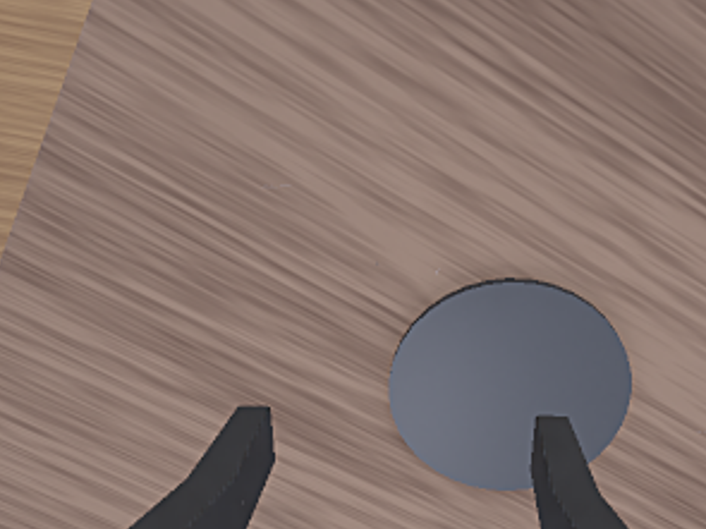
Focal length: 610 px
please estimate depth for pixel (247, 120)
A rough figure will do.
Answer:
0.2 meters.
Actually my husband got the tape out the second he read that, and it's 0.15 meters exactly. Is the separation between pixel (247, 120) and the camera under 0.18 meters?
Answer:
Yes
